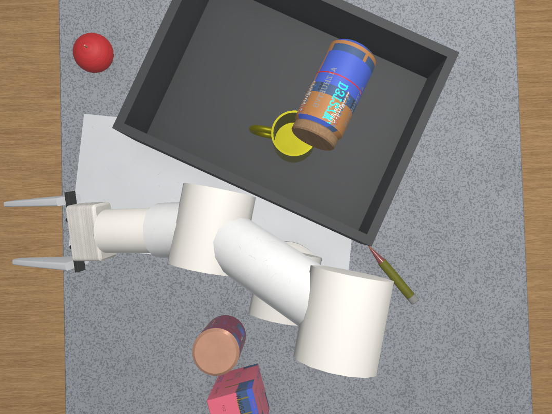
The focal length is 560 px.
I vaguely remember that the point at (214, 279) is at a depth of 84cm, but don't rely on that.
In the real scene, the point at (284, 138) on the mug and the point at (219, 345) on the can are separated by 33.9cm, point to point.
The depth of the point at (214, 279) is 90.8cm.
